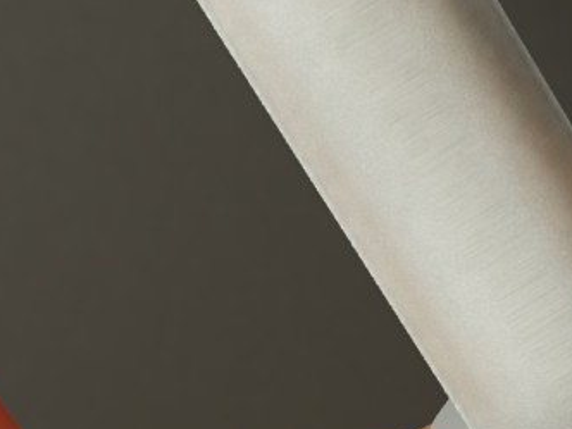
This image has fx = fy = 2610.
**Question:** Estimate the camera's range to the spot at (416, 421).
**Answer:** 63.8 cm

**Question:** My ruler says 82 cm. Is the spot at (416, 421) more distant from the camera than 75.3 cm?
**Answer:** yes

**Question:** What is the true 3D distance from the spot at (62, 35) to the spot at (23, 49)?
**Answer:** 1.3 cm

